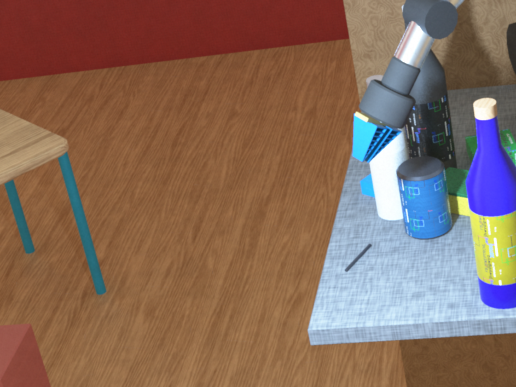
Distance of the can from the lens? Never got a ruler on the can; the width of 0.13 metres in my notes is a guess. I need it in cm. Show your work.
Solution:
True size ≈ 7.2 cm
Edge pixels: (400, 201), (447, 194)
Apparent size = sqrt((447 - 400)^2 + (201 - 194)^2) = 48 px
Focal length ≈ 1420 px
Distance from the camera = focal length * true size / apparent size = 1420 * 7.2 / 48 = 213.0 cm
